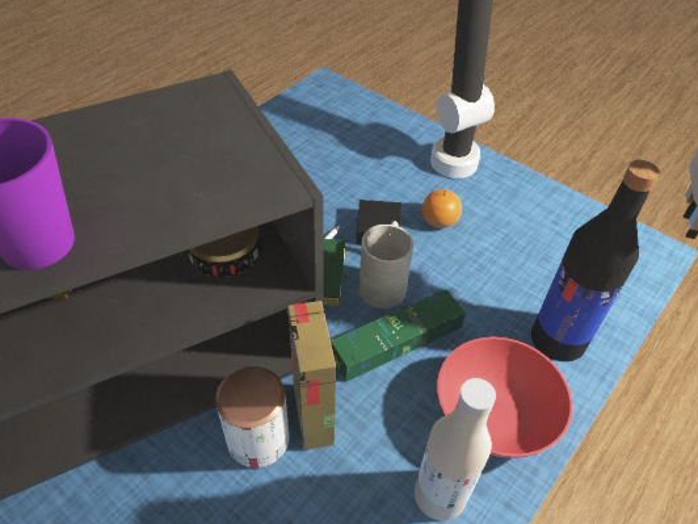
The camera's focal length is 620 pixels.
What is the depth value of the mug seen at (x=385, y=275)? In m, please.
About 0.827 m from the camera.
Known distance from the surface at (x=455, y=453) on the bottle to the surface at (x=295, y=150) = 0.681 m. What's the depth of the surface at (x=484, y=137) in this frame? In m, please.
That's 2.599 m.
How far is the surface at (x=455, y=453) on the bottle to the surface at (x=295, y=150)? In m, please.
0.681 m
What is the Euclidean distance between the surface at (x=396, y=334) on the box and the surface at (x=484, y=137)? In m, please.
I get 1.956 m.
